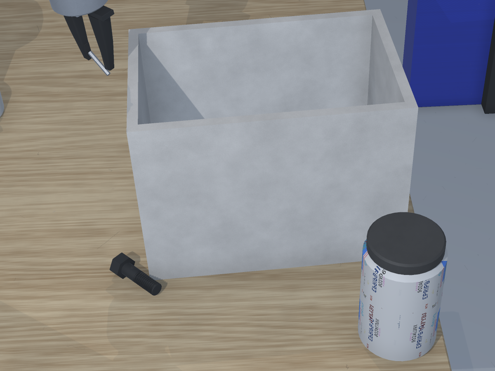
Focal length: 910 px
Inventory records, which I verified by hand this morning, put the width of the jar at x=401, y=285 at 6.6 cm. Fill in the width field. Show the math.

Real span = 6.6 cm, as given
Answer: 6.6 cm
